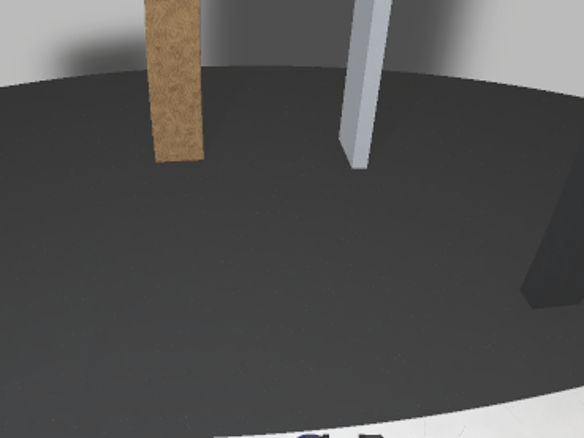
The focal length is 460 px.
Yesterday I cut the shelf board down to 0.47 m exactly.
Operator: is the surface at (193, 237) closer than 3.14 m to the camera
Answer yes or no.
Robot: yes
